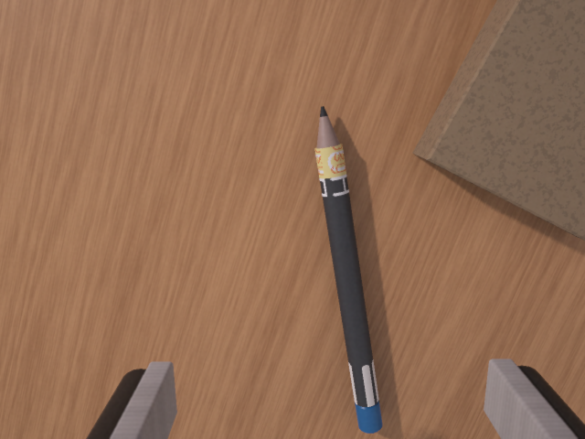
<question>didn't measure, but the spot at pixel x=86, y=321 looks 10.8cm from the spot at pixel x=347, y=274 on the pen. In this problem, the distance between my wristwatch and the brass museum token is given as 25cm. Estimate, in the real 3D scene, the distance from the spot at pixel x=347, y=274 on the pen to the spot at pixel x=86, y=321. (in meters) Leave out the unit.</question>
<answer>0.114</answer>
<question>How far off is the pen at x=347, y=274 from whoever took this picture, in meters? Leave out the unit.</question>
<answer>0.18</answer>
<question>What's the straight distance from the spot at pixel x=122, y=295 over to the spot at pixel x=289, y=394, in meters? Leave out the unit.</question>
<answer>0.084</answer>
